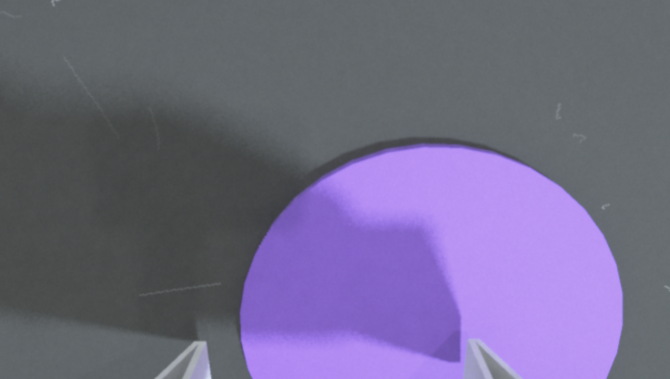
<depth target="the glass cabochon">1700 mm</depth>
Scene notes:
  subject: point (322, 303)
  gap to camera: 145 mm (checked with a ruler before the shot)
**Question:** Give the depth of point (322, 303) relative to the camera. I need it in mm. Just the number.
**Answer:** 145

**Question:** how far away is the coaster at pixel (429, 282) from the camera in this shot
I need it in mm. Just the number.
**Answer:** 142

